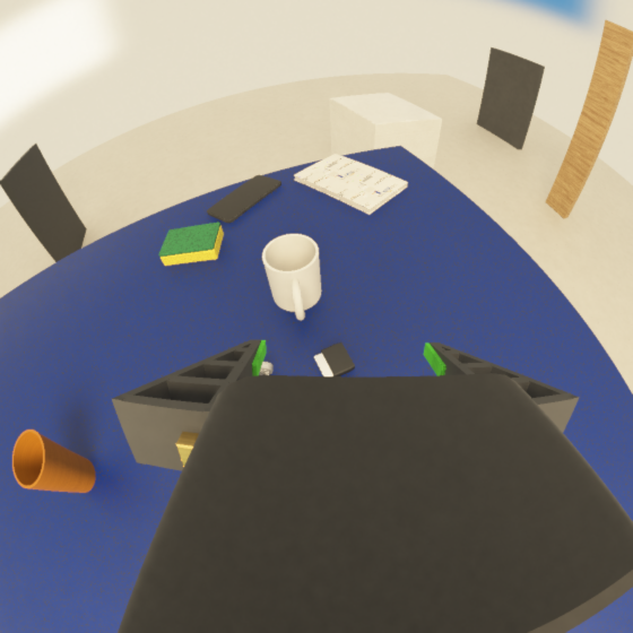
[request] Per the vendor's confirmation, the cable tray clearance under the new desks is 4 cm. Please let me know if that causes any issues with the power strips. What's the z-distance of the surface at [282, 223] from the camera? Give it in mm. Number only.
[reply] 510
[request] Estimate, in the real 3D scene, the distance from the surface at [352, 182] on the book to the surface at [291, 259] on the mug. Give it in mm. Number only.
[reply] 251
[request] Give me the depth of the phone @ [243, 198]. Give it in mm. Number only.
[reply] 551
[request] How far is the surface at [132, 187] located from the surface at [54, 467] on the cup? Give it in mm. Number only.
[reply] 2628
